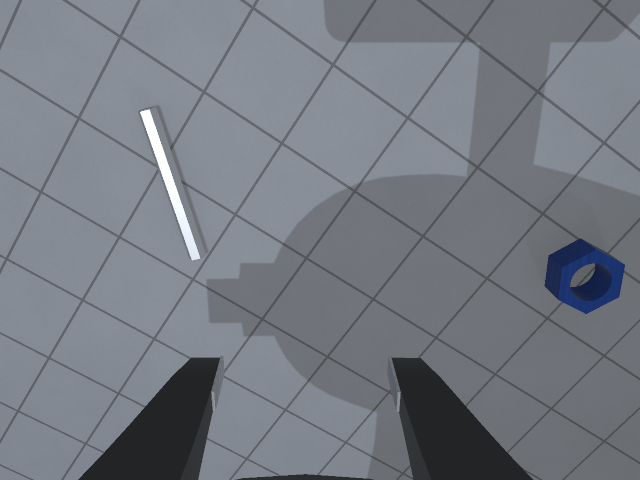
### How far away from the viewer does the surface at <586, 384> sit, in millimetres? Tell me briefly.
195 millimetres or so.

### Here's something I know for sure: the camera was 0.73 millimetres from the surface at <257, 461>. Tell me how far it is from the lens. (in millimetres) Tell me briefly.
That 0.73 millimetres doesn't fit this picture. I'd estimate 202 millimetres.

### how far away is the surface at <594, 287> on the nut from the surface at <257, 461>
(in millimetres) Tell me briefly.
~135 millimetres

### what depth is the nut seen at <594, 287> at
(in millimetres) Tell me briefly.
Somewhere near 176 millimetres.

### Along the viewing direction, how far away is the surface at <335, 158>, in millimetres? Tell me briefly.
About 163 millimetres from the camera.

